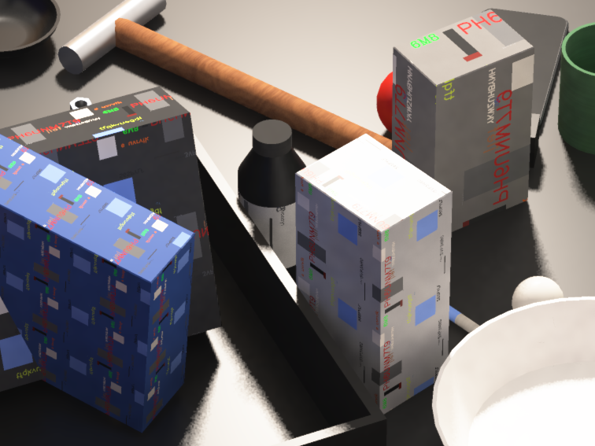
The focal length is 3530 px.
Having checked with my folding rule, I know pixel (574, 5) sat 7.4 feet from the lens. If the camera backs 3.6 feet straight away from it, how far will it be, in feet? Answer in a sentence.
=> That would be 11 feet.
